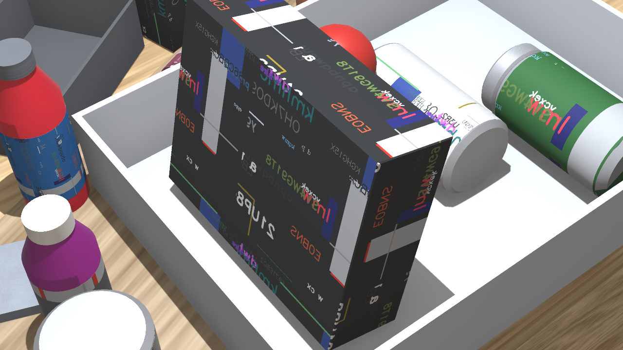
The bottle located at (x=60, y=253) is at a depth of 23.8 inches.
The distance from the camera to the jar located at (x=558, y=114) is 28.5 inches.
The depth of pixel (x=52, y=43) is 35.3 inches.
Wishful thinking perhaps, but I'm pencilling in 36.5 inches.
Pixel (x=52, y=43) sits 35.3 inches from the camera.
